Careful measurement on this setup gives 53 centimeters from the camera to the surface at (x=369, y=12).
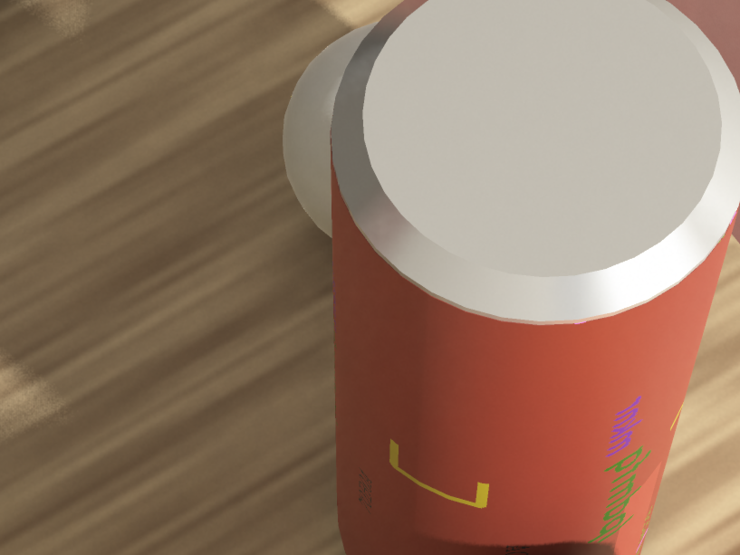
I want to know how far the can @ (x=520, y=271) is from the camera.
33 centimeters.

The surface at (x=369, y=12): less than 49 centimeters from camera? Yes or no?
No.

